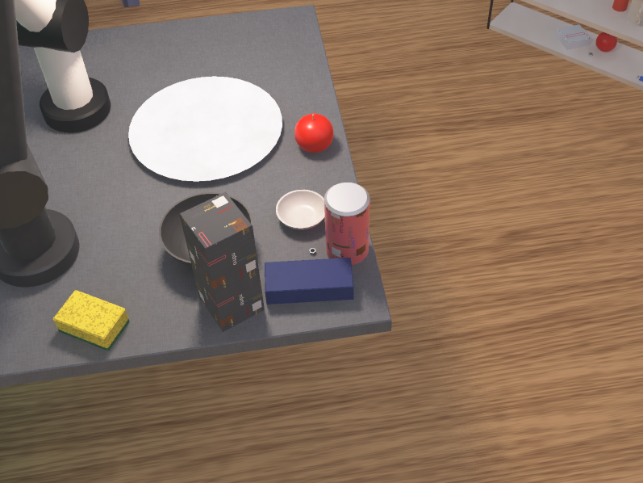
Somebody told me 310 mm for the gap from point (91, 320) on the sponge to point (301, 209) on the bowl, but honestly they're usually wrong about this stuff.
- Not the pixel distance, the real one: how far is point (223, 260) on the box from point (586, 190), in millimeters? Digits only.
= 1433
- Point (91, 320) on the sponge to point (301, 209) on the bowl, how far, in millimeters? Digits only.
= 373
